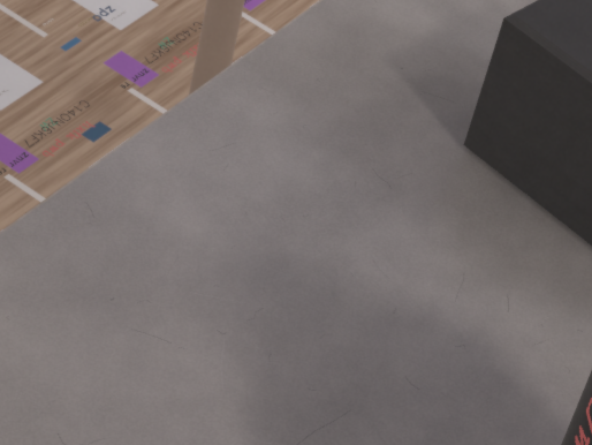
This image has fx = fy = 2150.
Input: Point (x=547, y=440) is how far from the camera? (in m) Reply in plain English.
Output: About 0.619 m from the camera.
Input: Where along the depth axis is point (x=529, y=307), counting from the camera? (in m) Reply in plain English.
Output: Roughly 0.658 m.
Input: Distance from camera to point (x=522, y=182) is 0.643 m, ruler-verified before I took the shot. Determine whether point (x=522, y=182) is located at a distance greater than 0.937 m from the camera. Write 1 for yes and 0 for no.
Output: 0
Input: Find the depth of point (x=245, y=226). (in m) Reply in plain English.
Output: That's 0.614 m.
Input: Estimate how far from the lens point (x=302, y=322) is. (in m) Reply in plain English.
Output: It's 0.591 m away.
